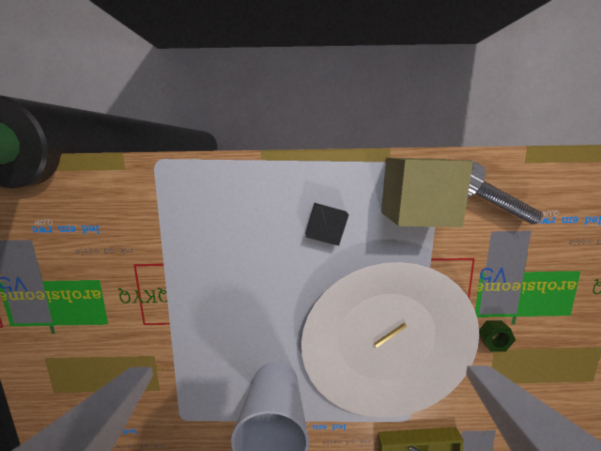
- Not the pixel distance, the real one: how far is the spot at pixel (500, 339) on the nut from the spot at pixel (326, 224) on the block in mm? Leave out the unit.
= 265
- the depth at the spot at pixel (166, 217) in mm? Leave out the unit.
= 338
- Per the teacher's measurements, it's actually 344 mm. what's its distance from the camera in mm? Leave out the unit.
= 344
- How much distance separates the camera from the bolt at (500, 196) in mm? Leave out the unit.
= 316
